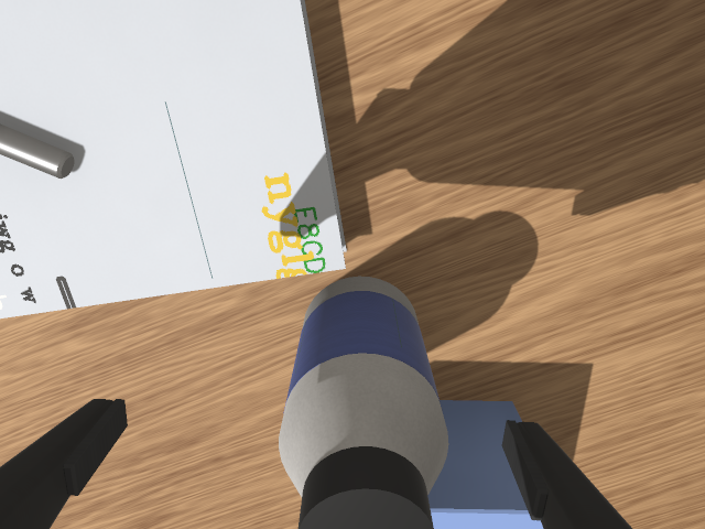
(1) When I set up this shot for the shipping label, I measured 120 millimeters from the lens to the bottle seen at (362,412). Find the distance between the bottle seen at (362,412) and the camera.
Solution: The bottle seen at (362,412) has a depth from the camera of 120 millimeters.
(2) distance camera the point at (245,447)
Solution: The point at (245,447) is at a depth of 220 millimeters.
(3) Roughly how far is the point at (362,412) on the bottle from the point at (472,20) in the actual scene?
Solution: The straight-line distance between the point at (362,412) on the bottle and the point at (472,20) is 128 millimeters.
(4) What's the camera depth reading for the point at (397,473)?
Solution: The point at (397,473) sits 108 millimeters from the camera.
